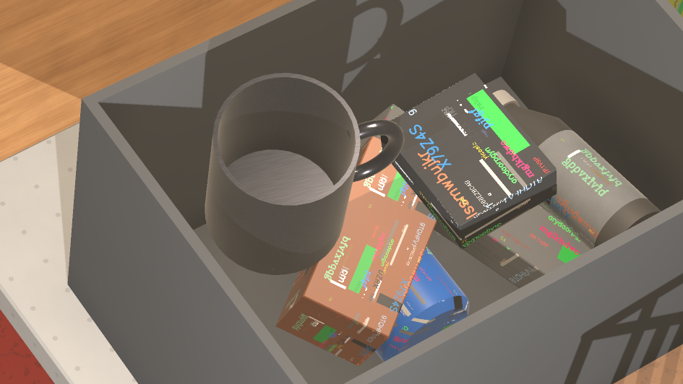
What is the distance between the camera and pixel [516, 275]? around 1.84 metres
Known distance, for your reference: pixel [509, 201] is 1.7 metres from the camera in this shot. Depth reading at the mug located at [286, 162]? around 1.74 metres
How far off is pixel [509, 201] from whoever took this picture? 1.7 metres
